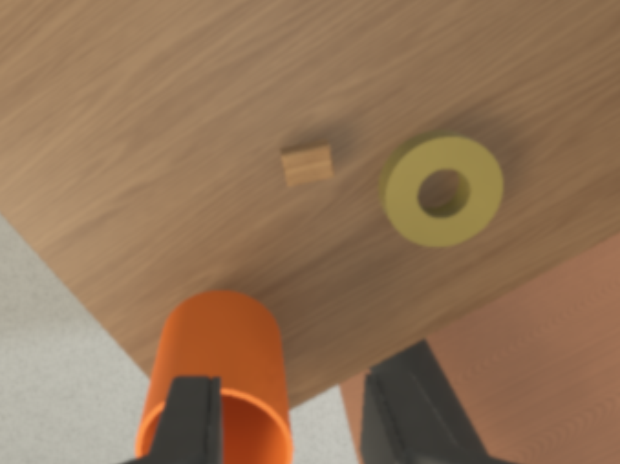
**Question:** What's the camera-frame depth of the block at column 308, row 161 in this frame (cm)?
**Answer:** 32.4 cm or so.

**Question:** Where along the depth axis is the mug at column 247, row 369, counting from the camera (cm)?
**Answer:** It's about 30.1 cm away.

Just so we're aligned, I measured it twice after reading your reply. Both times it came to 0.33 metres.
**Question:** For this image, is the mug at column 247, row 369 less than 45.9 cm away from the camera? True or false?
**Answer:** true

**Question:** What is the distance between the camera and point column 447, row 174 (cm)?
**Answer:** The camera is 39.3 cm from point column 447, row 174.

